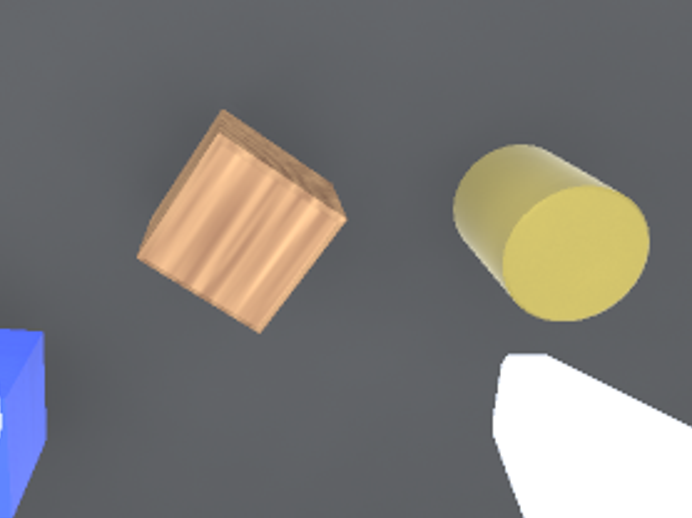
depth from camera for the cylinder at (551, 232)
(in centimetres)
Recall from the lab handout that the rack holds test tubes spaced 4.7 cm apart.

14.3 cm

